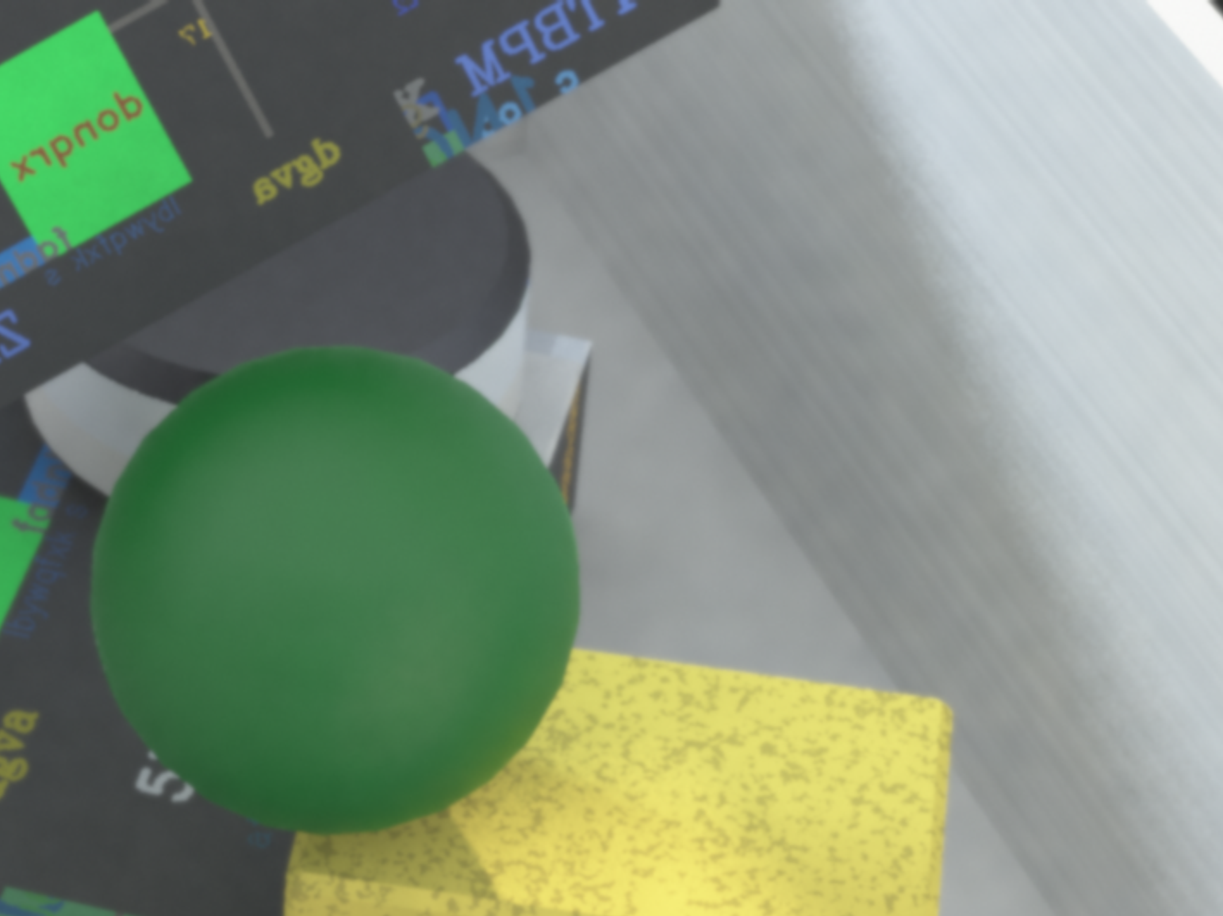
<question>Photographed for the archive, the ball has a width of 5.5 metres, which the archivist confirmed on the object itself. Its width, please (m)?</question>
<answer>5.5 metres can't be right. It looks like about 0.065 metres.</answer>
